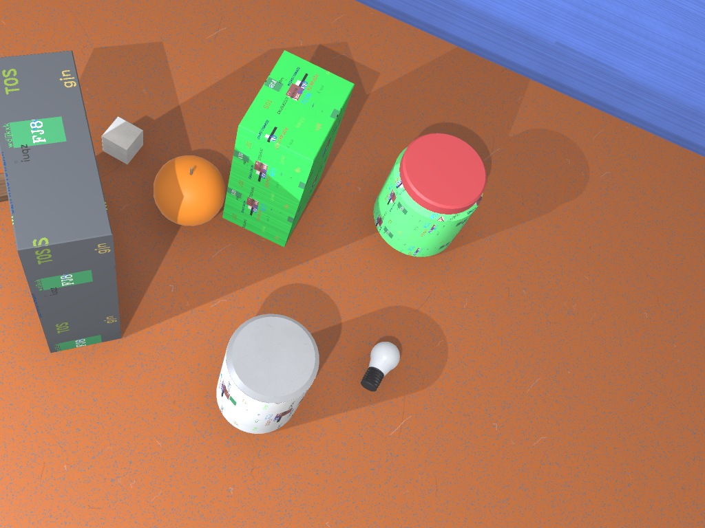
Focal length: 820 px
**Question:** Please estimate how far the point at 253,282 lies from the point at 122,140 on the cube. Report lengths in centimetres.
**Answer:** That's roughly 18.6 cm.

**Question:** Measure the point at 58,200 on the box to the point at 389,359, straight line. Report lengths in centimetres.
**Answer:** They're about 33.6 cm apart.

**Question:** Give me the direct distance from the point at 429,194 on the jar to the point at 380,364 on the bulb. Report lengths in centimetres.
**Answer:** Looks like 16.3 cm.

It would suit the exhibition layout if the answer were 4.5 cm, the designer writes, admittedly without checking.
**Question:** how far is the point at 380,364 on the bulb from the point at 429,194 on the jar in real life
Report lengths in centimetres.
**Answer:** The distance is about 16.3 cm.

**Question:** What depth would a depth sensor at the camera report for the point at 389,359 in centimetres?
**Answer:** About 75.5 cm from the camera.

